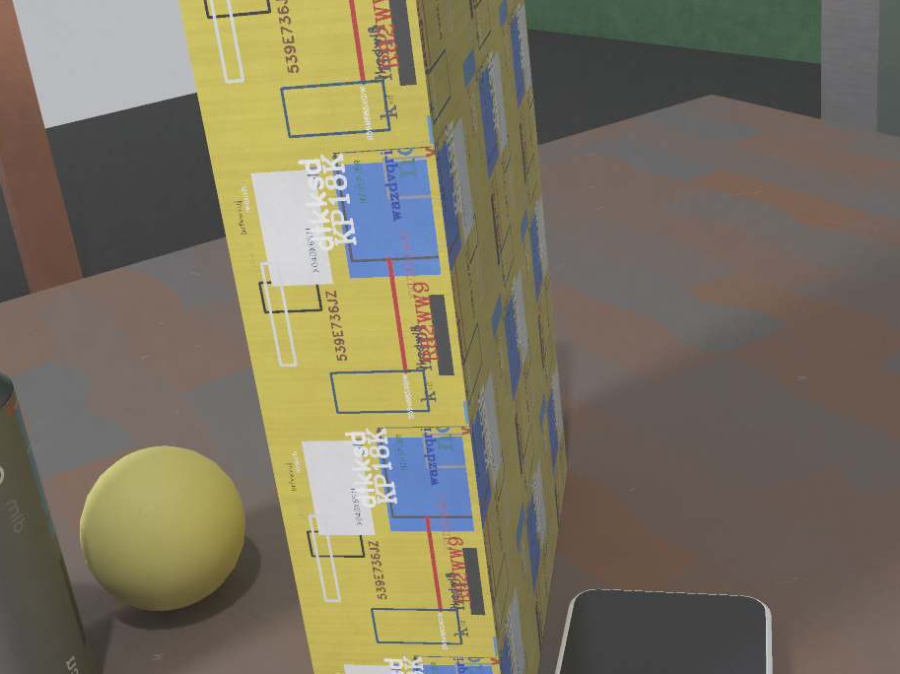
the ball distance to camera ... 0.48 metres
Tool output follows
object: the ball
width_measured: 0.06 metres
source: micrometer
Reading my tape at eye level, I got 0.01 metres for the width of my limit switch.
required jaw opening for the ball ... 0.06 metres
